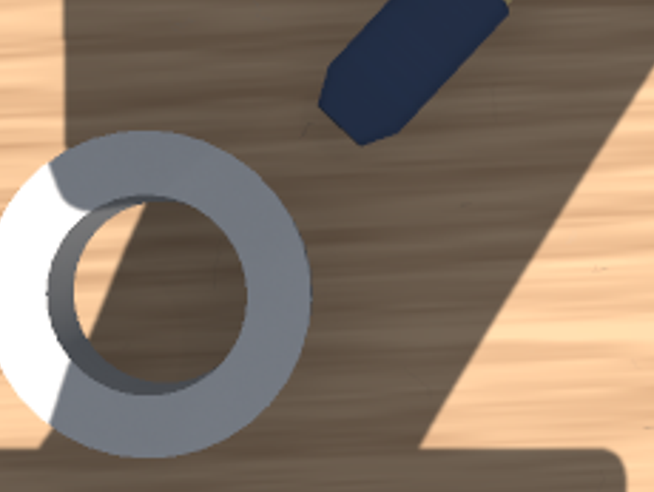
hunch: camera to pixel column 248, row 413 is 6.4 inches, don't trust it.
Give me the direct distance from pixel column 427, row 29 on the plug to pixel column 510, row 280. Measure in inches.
1.8
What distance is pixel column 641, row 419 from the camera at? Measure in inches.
7.7
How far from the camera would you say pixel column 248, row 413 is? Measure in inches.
7
